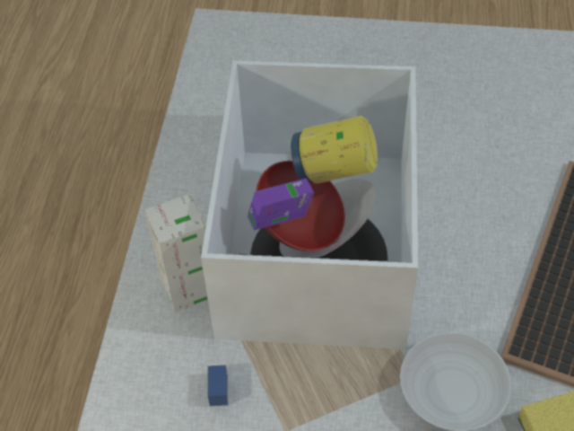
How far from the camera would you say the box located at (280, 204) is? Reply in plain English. Relative to the camera, the box located at (280, 204) sits at a depth of 1.39 m.
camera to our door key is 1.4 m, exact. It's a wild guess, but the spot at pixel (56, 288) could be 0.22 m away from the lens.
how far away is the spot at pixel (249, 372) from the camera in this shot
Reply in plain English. Relative to the camera, the spot at pixel (249, 372) sits at a depth of 1.44 m.
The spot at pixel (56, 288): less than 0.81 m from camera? No.
